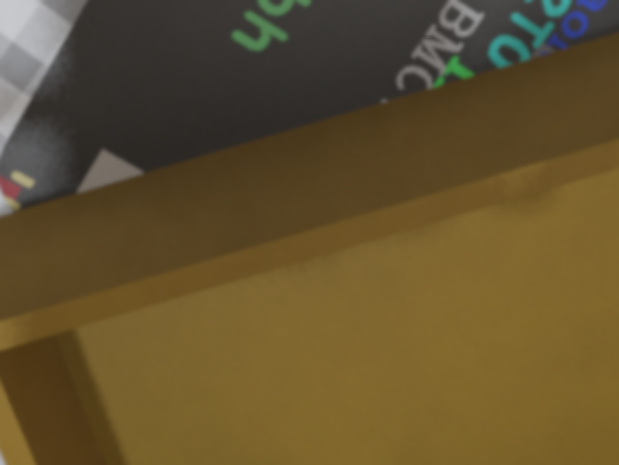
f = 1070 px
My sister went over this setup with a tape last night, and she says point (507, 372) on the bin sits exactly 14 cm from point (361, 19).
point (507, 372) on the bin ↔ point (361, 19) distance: 14 cm
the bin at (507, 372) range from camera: 39 cm
